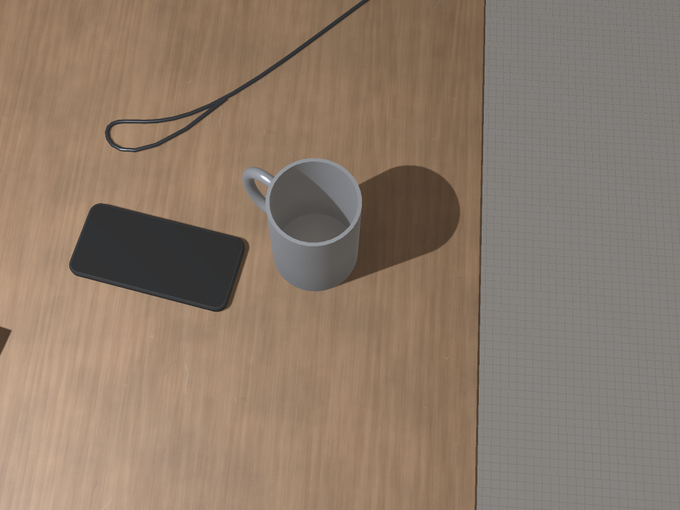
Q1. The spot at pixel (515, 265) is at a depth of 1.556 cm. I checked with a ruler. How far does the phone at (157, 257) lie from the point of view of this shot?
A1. About 0.826 metres.

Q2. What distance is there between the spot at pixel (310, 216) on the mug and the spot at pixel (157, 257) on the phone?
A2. About 0.139 metres.

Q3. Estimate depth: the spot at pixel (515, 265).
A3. I think there's been a mix-up: it looks like 1.556 metres, not 1.556 cm.

